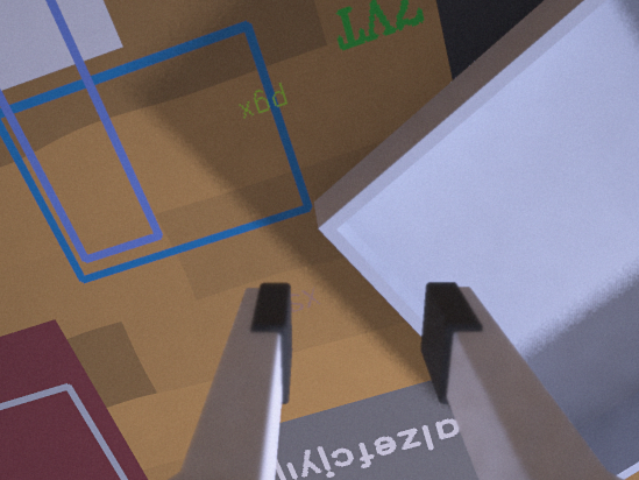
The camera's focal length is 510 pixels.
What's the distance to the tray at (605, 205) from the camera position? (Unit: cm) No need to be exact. 19
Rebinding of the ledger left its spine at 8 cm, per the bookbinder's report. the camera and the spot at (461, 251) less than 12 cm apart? Nope.
